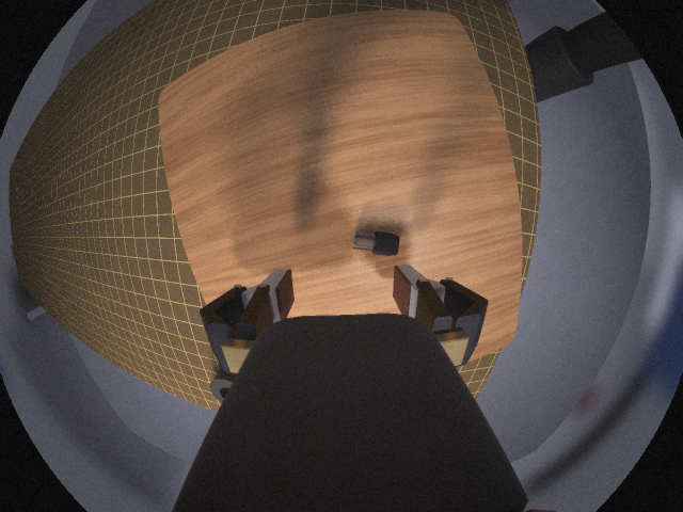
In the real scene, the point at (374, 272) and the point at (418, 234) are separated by 46 mm, point to point.
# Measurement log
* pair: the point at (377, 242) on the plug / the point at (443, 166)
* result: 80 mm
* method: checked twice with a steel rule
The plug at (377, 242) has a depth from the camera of 156 mm.
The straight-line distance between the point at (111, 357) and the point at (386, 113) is 566 mm.
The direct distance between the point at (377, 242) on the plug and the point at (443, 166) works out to 80 mm.
